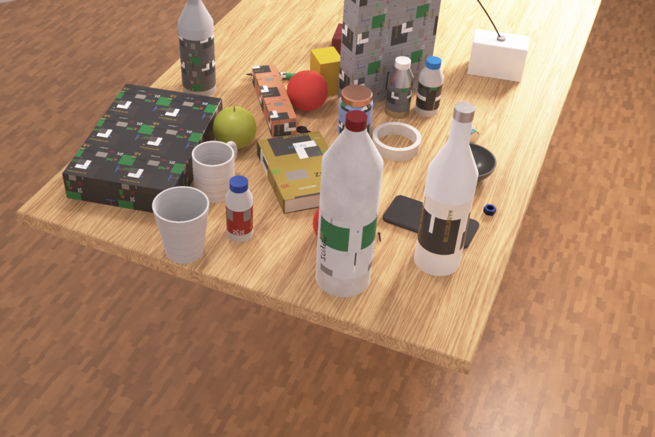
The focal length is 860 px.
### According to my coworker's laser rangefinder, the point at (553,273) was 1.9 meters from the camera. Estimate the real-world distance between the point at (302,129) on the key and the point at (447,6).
0.49 meters

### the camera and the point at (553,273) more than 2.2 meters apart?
no

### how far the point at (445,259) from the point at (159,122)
0.45 meters

